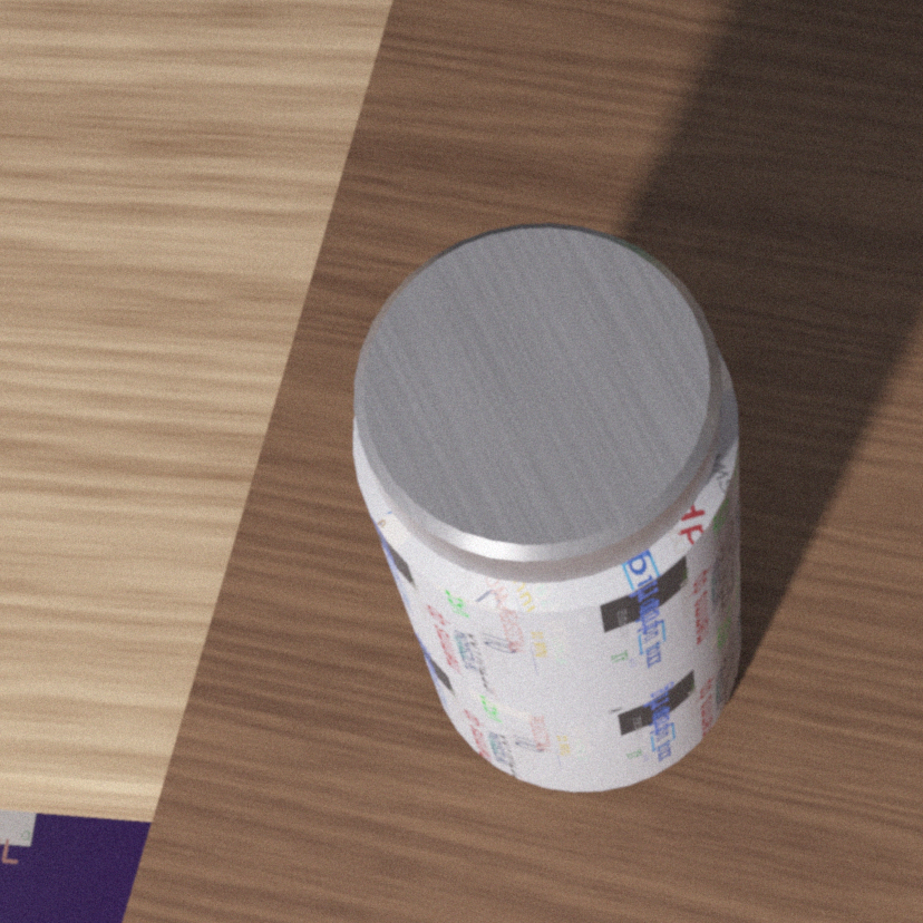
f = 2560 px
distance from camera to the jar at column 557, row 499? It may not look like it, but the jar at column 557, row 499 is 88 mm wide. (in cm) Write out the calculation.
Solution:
Physical size = 8.8 cm (given)
Opposite edges: (369, 509), (737, 505)
Apparent size = sqrt((737 - 369)^2 + (509 - 505)^2) = 368 px
Distance = focal length * physical size / apparent size = 2560 * 8.8 / 368 = 61.2 cm
